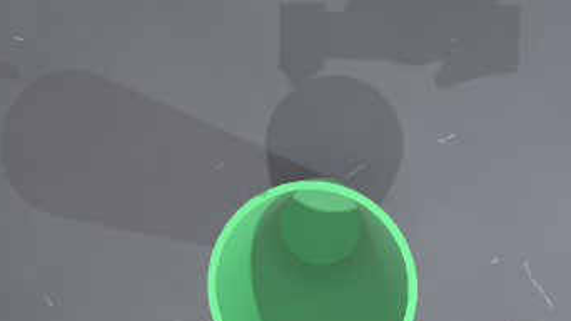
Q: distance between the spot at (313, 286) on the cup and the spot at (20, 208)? Approx. 188 mm.
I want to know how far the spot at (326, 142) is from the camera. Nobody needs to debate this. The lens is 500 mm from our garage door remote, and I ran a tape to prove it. Approx. 282 mm.
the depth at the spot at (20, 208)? Approx. 306 mm.
